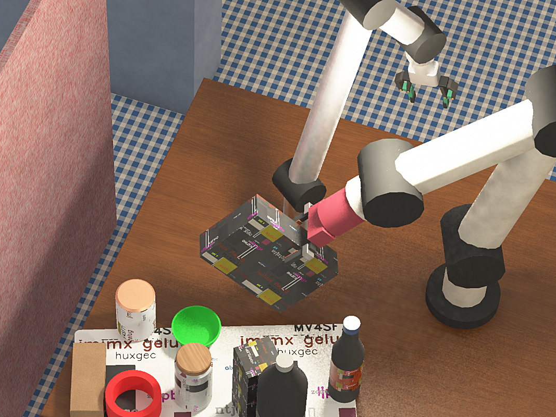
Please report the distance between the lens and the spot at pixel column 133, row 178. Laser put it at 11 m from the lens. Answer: 11 m
